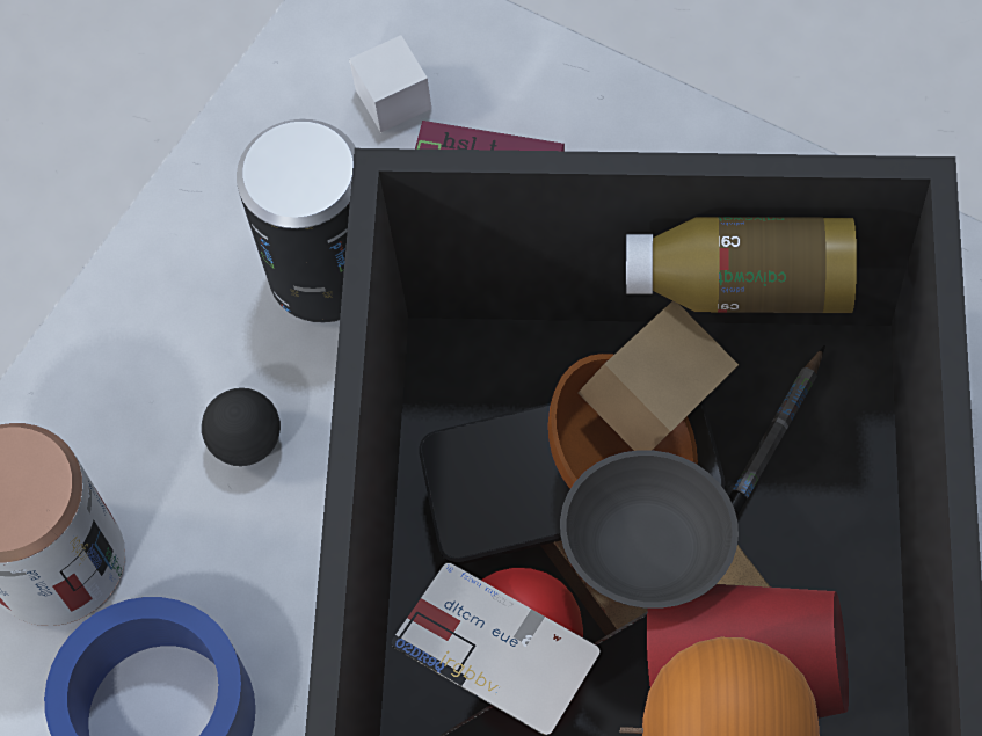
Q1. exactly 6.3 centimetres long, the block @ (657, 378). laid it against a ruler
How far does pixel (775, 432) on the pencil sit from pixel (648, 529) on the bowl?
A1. 14.6 centimetres

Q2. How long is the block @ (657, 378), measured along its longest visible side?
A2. 6.3 centimetres

